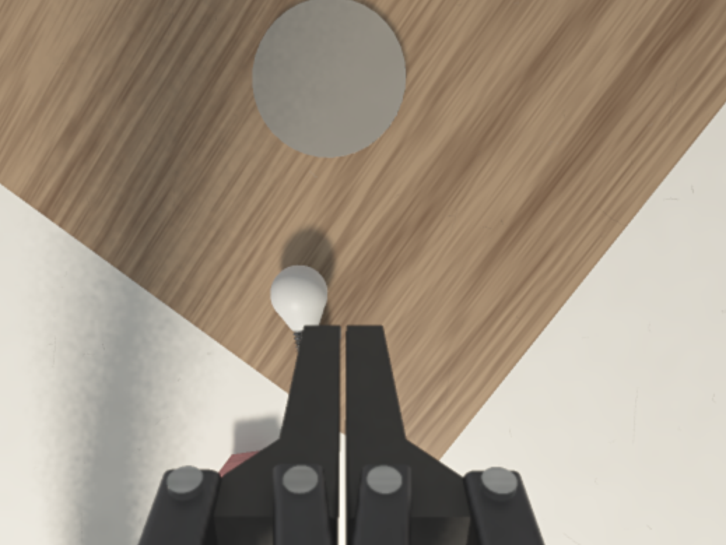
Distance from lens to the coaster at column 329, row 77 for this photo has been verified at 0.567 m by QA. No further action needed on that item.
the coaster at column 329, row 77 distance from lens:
0.567 m
